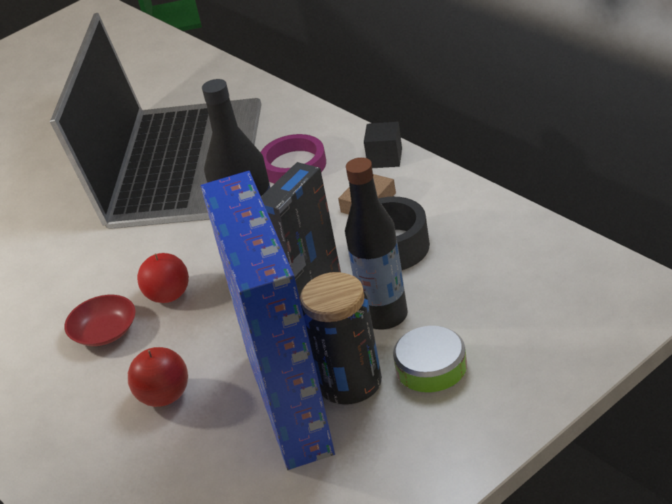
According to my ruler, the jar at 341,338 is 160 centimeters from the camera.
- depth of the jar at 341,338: 160 centimeters
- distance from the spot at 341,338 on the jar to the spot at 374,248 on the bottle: 16 centimeters
